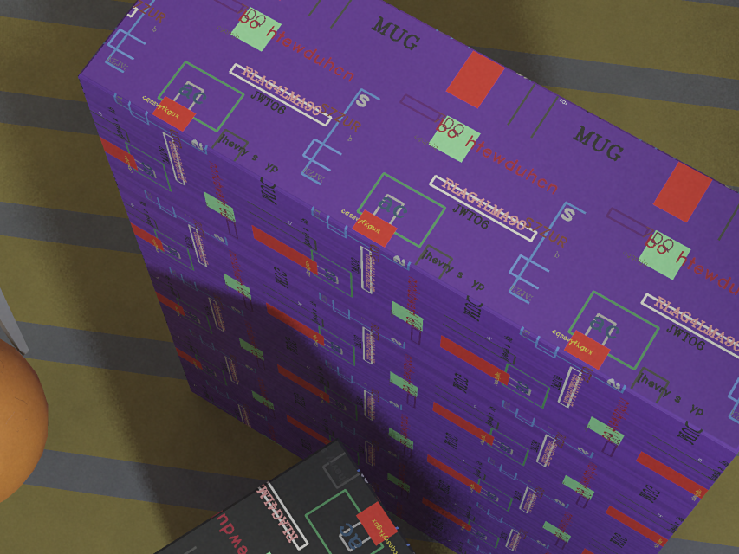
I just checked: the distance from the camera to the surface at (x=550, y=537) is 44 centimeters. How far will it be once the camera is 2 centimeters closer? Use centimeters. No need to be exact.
That comes to 42 centimeters.
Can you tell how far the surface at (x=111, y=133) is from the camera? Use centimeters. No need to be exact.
The depth at the surface at (x=111, y=133) is 36 centimeters.
